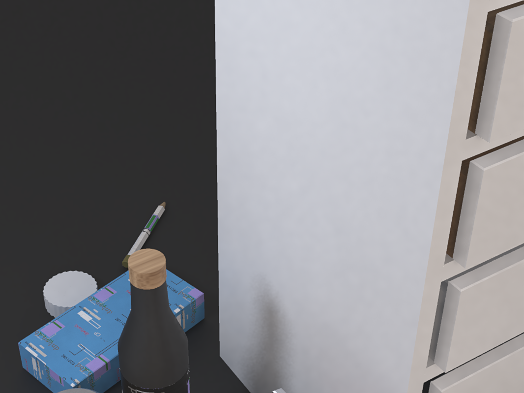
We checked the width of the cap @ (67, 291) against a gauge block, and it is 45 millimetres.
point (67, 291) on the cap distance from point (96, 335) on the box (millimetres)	73
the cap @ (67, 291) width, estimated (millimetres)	45
